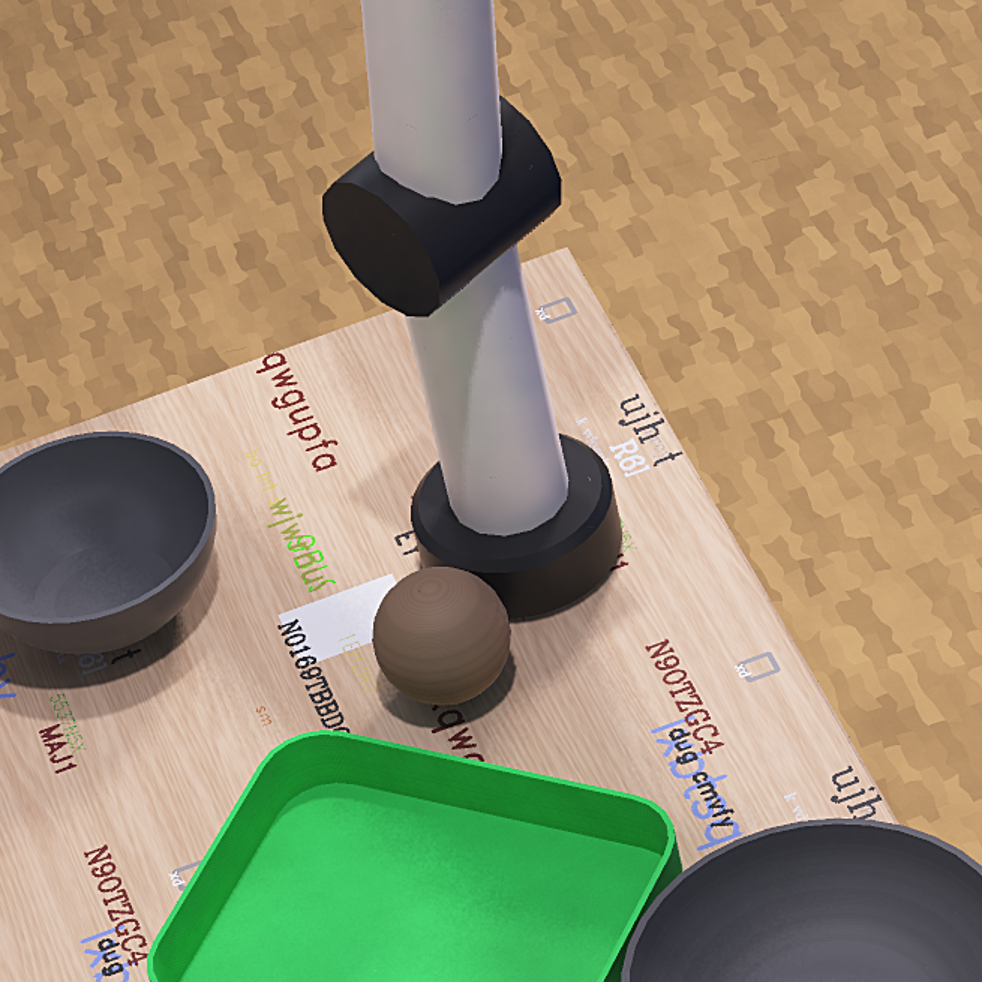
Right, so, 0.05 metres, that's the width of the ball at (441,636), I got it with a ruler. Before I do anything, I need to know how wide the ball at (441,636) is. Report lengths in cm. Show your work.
Physical size = 5.0 cm (from the question)
So the width is 5.0 cm.
